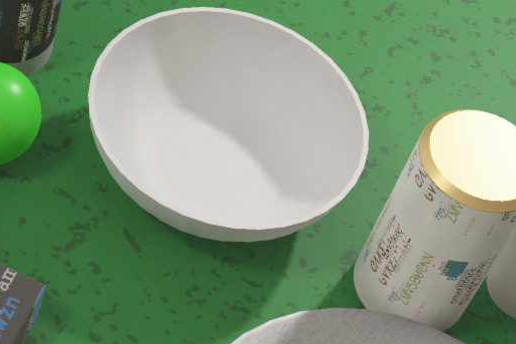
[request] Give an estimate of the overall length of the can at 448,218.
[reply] 0.12m
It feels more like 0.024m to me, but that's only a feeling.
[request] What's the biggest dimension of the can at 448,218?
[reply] 0.12m
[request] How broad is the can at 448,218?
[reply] 0.064m
